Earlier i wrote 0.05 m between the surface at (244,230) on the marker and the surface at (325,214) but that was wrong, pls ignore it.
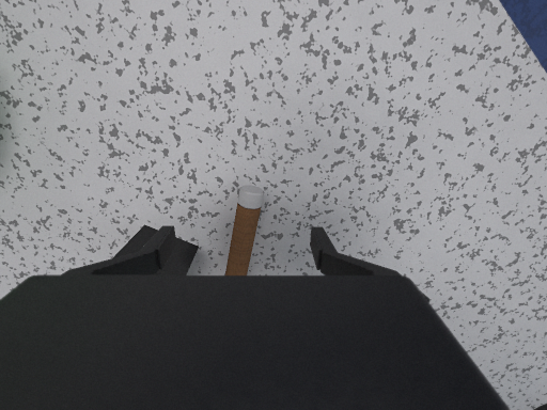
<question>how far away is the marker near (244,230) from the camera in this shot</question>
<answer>Roughly 0.18 m.</answer>
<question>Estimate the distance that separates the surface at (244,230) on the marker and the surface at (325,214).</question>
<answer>Roughly 0.06 m.</answer>
